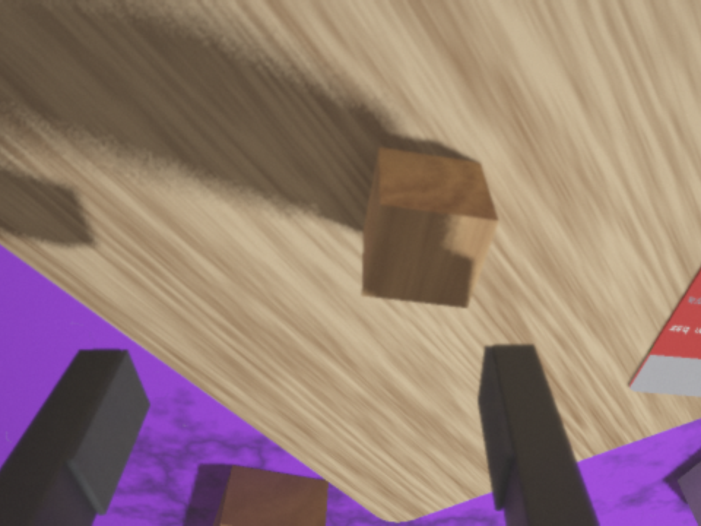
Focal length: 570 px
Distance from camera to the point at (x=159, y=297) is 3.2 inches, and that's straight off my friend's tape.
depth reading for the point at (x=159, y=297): 3.2 inches.
